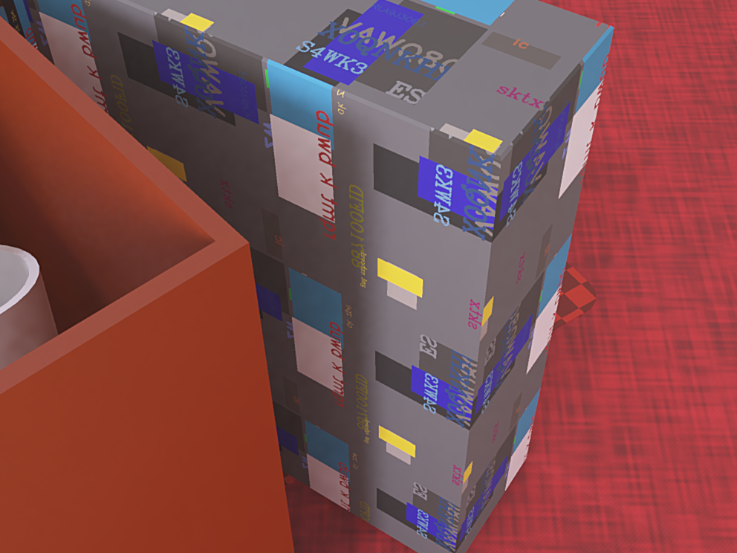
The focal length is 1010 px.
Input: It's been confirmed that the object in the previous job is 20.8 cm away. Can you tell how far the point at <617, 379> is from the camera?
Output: 46 cm.
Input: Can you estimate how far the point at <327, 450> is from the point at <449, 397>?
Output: 9.2 cm.
